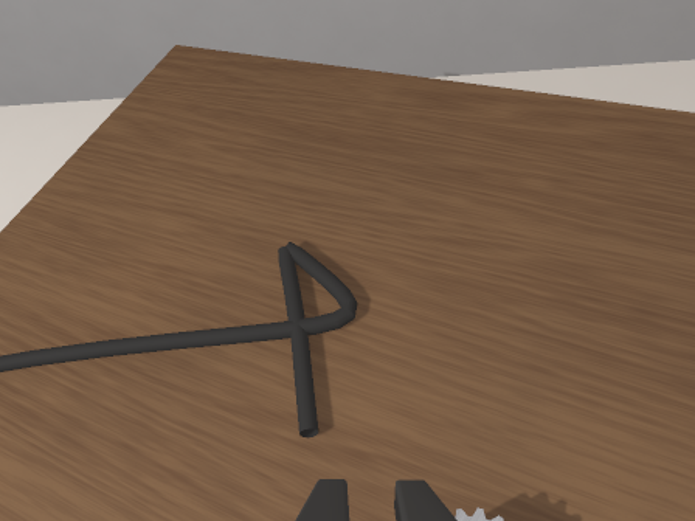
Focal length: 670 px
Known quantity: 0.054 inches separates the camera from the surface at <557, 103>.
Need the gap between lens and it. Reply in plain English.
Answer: About 12 inches, going by the photo. Is 0.054 inches a typo?
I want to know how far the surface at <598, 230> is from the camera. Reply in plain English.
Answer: Maybe 10.1 inches.
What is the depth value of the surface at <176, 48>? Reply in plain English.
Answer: That's 15.6 inches.
